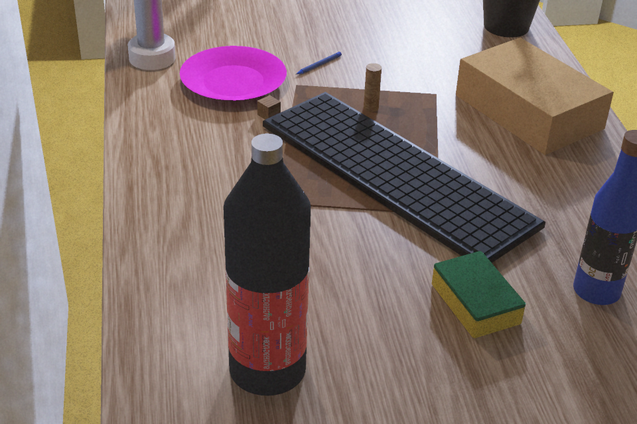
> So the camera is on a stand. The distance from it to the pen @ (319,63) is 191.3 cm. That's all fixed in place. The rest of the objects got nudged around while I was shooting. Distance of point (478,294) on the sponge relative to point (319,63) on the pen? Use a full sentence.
A straight line from point (319,63) on the pen to point (478,294) on the sponge would be 69.8 cm long.
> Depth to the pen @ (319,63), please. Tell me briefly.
The depth of the pen @ (319,63) is 191.3 cm.
